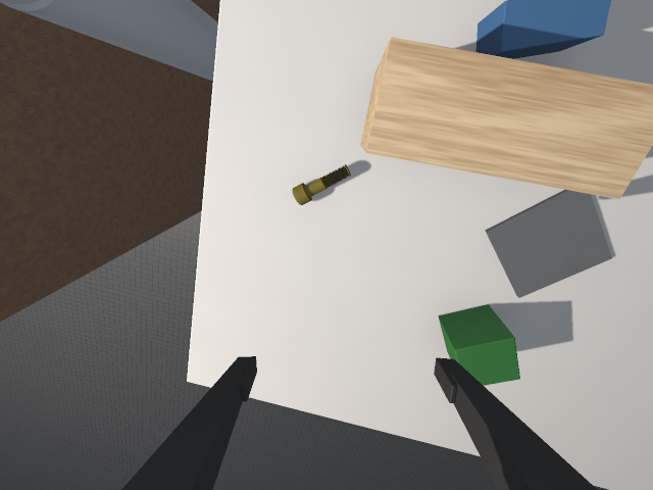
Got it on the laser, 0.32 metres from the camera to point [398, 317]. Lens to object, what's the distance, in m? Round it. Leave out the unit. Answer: 0.32
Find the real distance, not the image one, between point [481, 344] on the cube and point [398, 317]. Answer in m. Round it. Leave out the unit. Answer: 0.09
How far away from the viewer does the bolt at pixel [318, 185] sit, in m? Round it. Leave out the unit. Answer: 0.25
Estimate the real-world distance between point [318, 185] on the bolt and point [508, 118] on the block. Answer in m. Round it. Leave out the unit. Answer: 0.15
